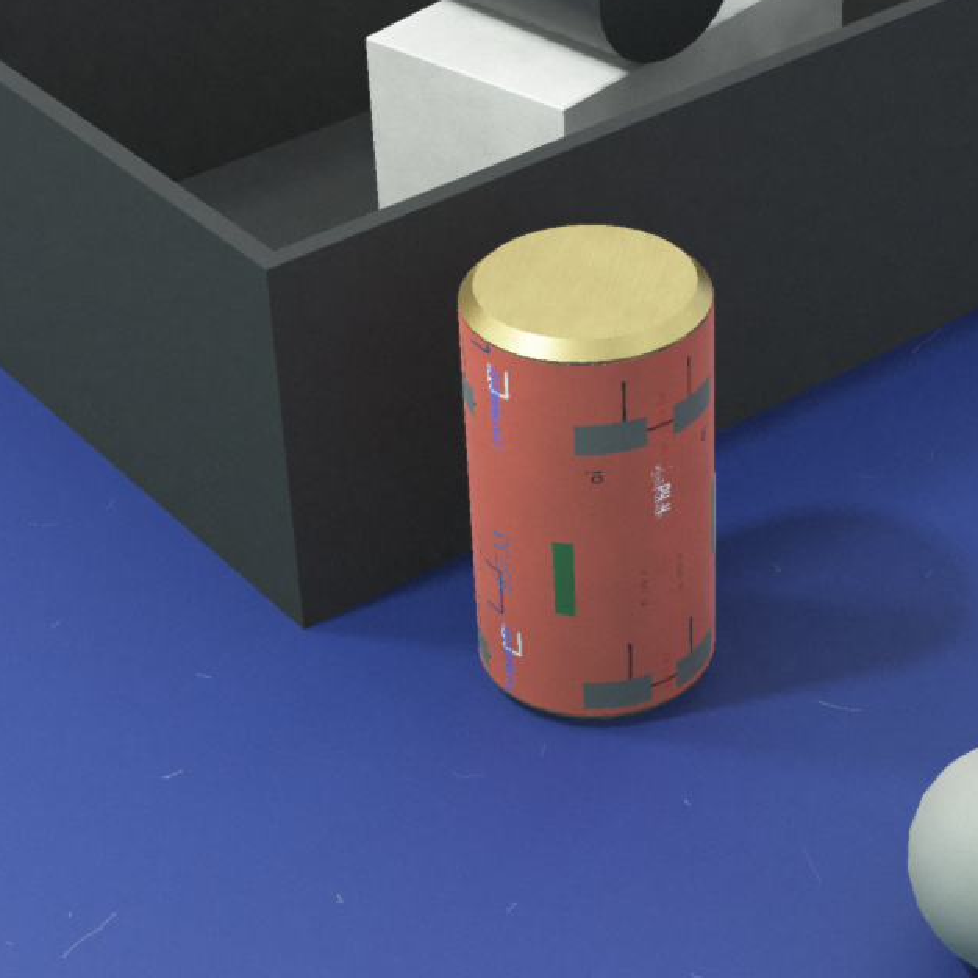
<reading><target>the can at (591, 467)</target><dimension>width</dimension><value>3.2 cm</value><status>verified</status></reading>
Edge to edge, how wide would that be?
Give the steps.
Physical span = 3.2 cm (given)
So the width is 3.2 cm.
